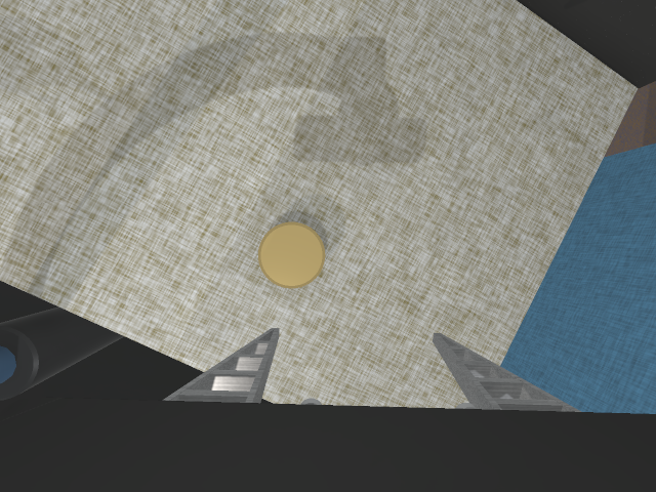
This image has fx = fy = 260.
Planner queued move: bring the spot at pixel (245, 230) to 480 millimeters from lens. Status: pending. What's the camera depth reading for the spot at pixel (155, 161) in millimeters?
334 millimeters

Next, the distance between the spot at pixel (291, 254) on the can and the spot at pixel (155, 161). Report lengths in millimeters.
217 millimeters

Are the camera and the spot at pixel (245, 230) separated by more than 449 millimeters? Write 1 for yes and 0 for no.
0

